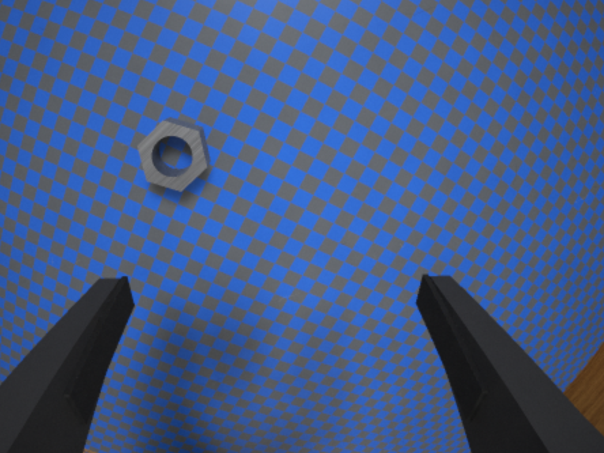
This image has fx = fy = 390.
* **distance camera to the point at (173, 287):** 22.7 centimetres
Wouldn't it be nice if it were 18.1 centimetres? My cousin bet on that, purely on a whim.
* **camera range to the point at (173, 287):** 22.7 centimetres
